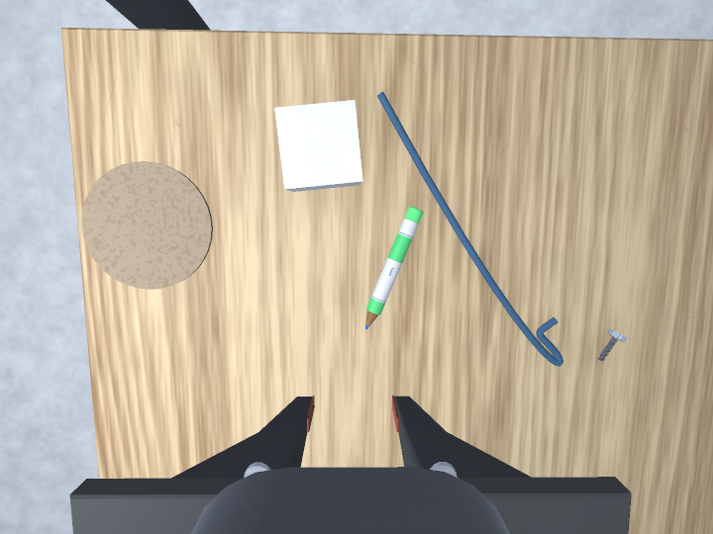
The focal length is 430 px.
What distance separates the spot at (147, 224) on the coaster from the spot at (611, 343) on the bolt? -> Around 386 millimeters, point to point.
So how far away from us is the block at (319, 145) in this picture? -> It's 284 millimeters away.
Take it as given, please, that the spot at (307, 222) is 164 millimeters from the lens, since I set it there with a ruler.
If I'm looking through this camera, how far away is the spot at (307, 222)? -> It's 164 millimeters, as stated.
